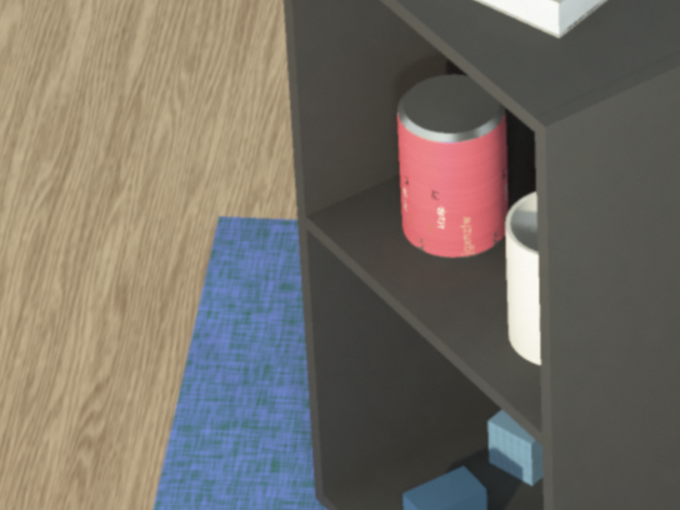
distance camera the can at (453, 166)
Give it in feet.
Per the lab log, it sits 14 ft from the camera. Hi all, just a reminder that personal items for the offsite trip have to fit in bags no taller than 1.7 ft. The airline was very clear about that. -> I'll go with the given 14 ft.
